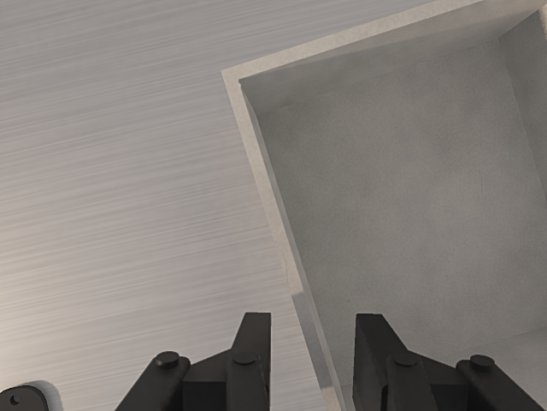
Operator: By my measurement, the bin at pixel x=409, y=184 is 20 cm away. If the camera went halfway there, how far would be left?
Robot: 10 cm
